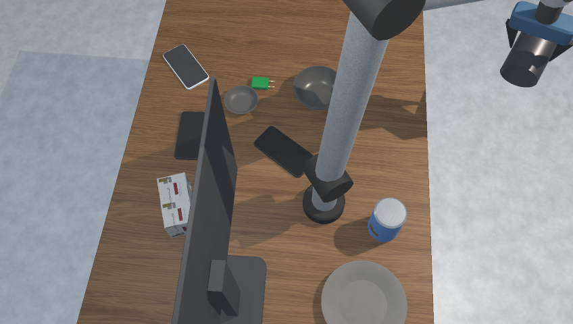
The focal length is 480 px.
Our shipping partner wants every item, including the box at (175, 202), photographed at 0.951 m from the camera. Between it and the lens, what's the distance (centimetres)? 113
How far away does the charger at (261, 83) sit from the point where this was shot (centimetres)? 134.8
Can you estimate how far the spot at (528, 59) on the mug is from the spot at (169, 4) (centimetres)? 103.4
